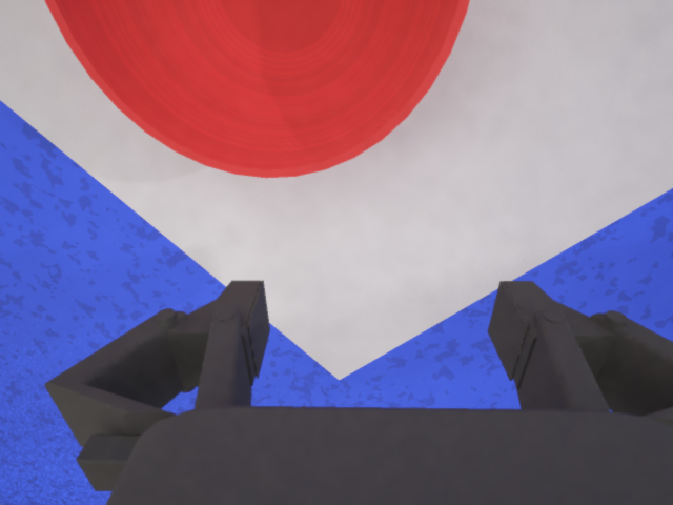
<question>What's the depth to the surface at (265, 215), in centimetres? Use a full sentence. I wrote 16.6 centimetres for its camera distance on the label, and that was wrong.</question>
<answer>The camera sees the surface at (265, 215) at a depth of 20.1 centimetres.</answer>
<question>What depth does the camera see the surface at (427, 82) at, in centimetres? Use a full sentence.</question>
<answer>The camera is separated from the surface at (427, 82) by 11.9 centimetres.</answer>
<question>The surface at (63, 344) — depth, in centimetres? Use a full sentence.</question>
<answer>Seen from the camera, the surface at (63, 344) lies at a depth of 25.6 centimetres.</answer>
